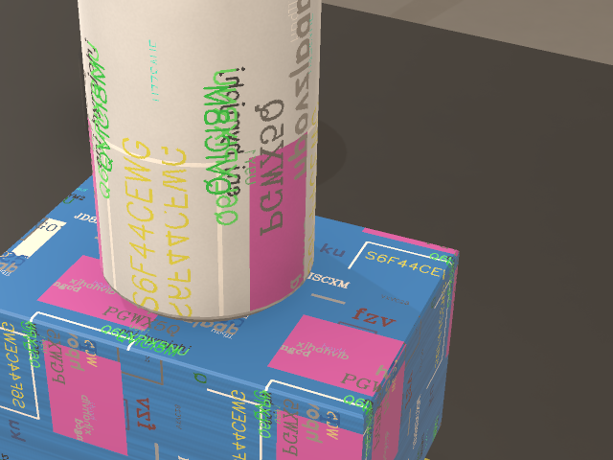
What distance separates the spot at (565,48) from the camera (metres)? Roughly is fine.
2.39m.
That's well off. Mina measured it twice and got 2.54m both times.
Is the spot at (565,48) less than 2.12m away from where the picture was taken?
No.
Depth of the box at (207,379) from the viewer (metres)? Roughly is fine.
0.37m.
